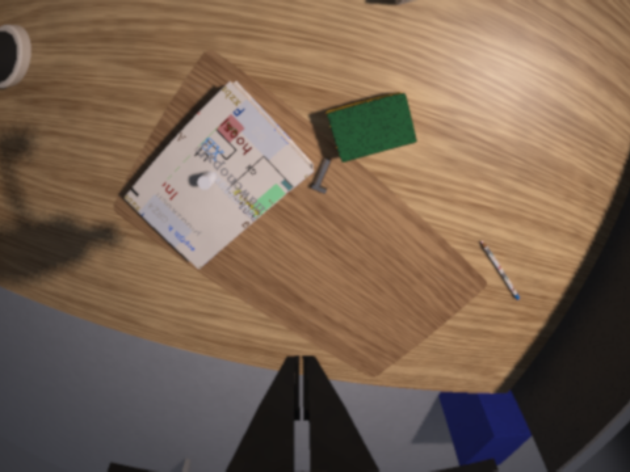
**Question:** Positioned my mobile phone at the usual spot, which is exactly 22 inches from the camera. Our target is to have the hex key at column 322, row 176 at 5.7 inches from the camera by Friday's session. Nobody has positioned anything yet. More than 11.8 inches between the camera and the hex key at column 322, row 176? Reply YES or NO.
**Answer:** YES

